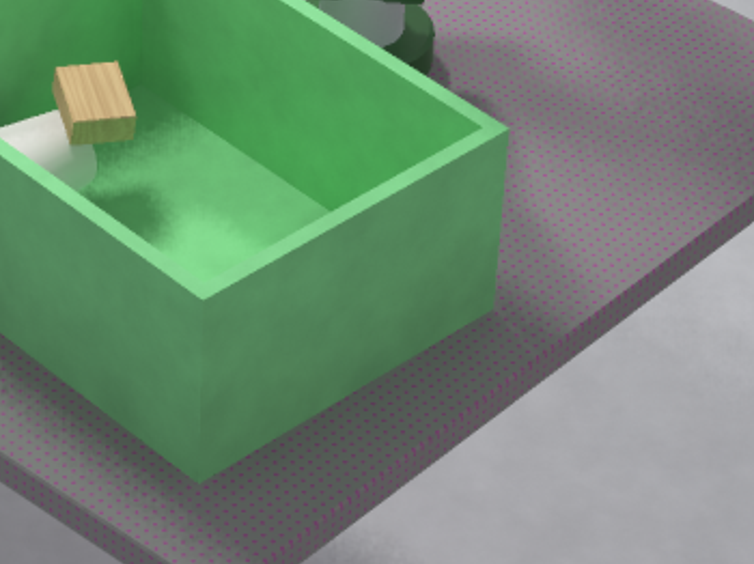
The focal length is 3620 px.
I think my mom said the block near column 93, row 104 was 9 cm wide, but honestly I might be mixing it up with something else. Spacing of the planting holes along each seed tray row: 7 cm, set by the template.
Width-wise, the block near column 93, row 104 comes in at 6 cm.
